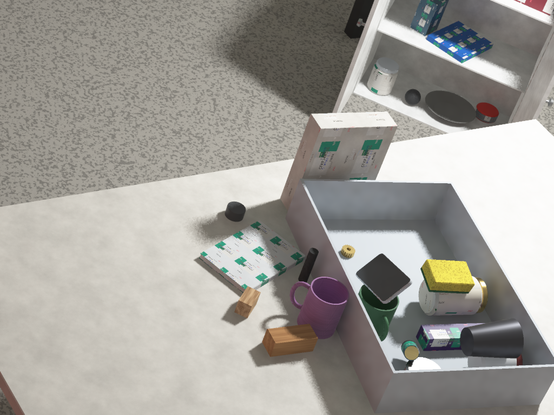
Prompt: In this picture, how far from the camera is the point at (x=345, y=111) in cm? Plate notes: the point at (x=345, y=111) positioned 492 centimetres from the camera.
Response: 492 centimetres

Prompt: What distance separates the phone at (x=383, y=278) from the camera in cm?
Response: 304 centimetres

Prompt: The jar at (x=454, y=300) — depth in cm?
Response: 316 centimetres

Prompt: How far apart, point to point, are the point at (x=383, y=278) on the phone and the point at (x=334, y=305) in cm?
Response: 13 centimetres

